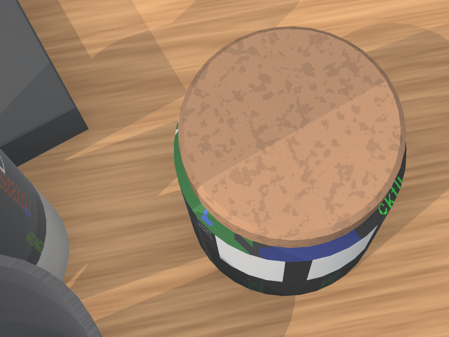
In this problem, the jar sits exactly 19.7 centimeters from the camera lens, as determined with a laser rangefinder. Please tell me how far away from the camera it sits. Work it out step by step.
Distance from the camera = 19.7 cm, as given
No estimate is needed, so the answer is 19.7 cm.
